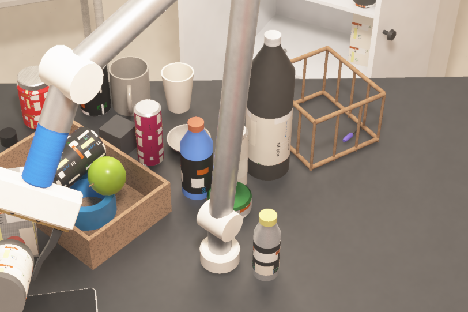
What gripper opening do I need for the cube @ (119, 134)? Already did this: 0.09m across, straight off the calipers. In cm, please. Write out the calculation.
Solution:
Real size ~ 9.0 cm (given)
No estimate is needed, so the answer is 9.0 cm.
